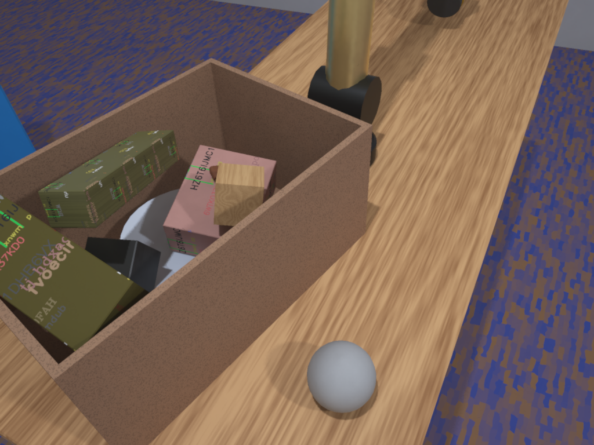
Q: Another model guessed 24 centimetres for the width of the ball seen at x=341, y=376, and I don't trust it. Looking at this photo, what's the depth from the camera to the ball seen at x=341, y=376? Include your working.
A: True size ≈ 6.4 cm
Edge pixels: (316, 351), (366, 401)
Size in pixels = √((366 - 316)² + (401 - 351)²) = 71 px
Focal length ≈ 500 px
Depth = focal length × true size / size in pixels = 500 × 6.4 / 71 = 45.1 cm
